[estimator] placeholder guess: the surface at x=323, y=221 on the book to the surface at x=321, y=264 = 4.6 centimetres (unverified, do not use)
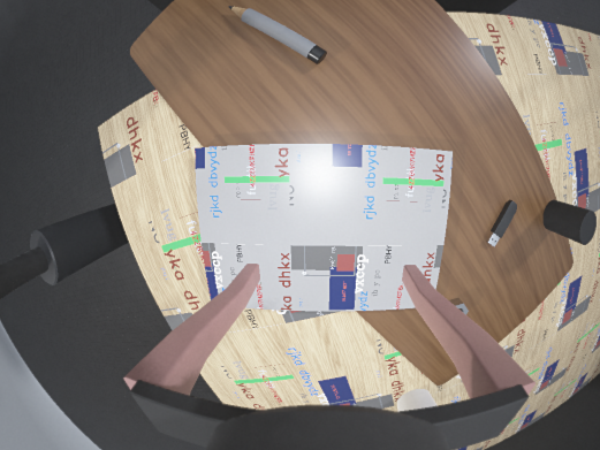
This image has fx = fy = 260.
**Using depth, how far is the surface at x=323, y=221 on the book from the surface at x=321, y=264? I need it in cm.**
4 centimeters

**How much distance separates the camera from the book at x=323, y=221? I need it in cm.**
22.2 centimeters

